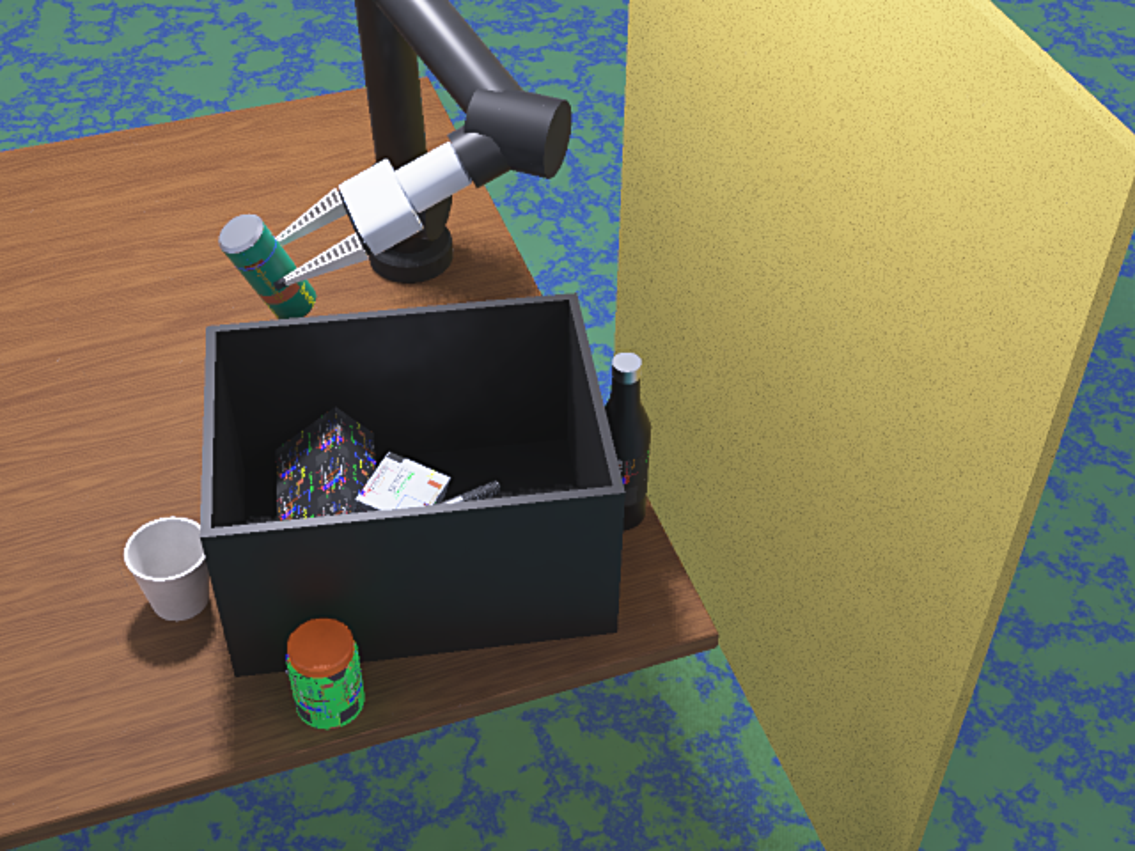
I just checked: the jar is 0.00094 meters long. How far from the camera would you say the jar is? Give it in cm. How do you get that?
0.00094 meters can't be right, so I'll go by the picture.
True span: about 11.3 cm
Opposite edges: (316, 619), (334, 727)
Apparent span = sqrt((334 - 316)^2 + (727 - 619)^2) = 109 px
Focal length: about 1490 px
Distance = focal length * true span / apparent span = 1490 * 11.3 / 109 = 154.5 cm
